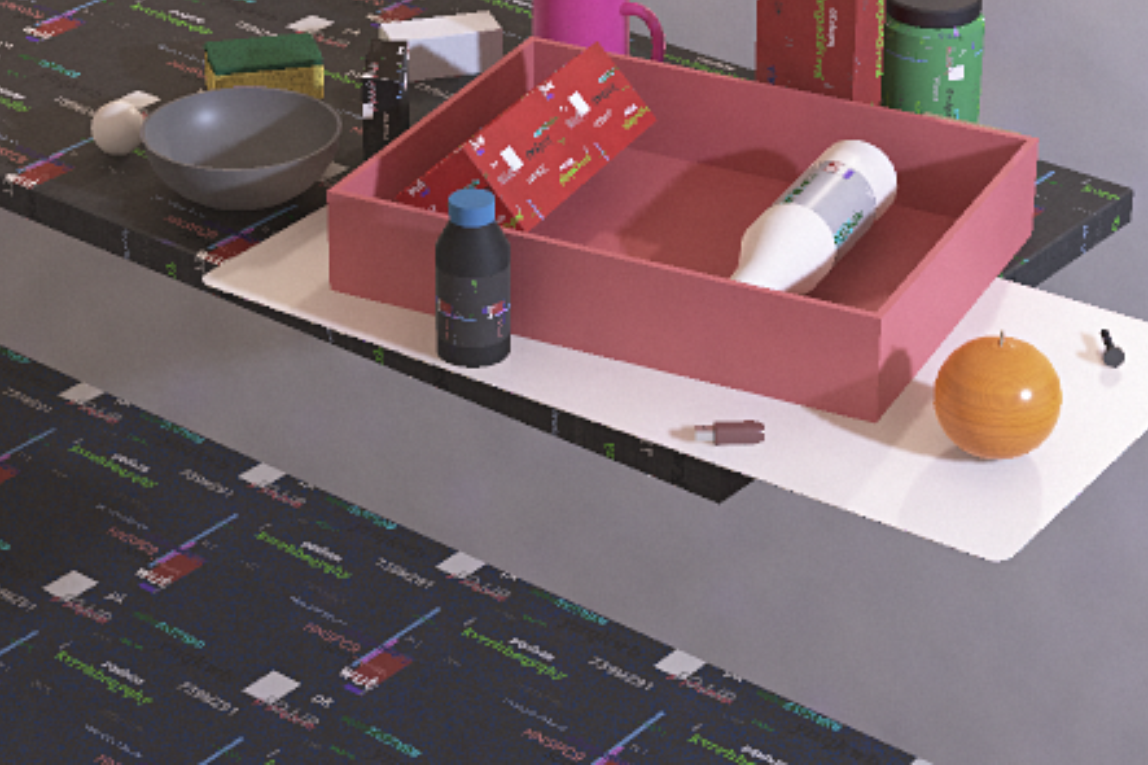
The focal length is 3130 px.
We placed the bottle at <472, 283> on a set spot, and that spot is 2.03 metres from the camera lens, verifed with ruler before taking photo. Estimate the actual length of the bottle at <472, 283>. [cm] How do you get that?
Depth = 203.0 cm (as stated)
Edges: (472, 190), (472, 366)
Size in pixels = 366 - 190 = 176 px
Actual size = depth * size in pixels / focal length = 203.0 * 176 / 3130 = 11.4 cm
